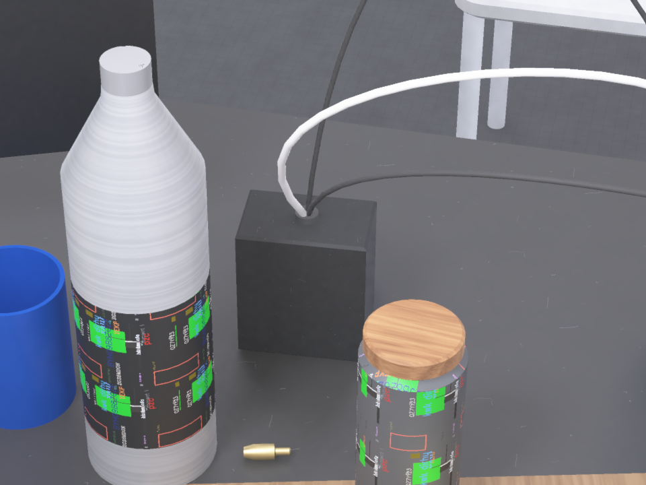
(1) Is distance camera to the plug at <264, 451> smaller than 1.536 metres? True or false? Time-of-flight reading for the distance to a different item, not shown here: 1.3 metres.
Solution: True
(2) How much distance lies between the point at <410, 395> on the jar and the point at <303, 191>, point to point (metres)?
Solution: 0.405
